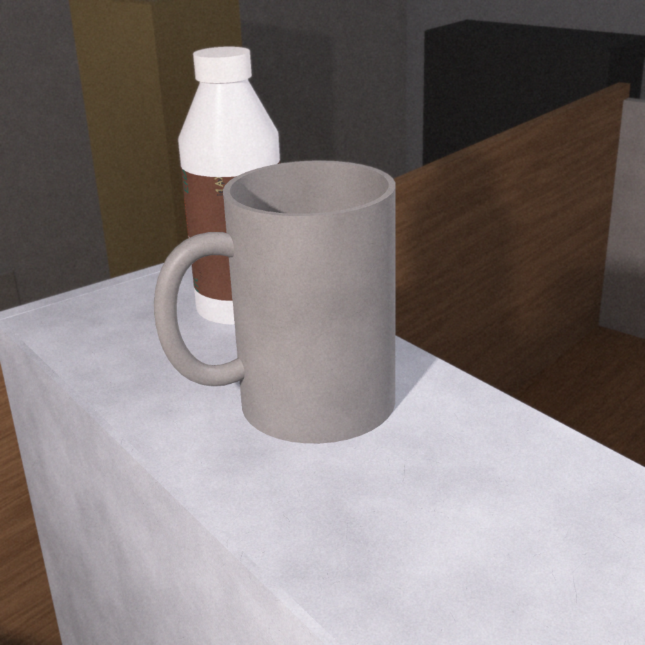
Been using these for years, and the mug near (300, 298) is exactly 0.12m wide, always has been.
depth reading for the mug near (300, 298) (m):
0.439
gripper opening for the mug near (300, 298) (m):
0.12
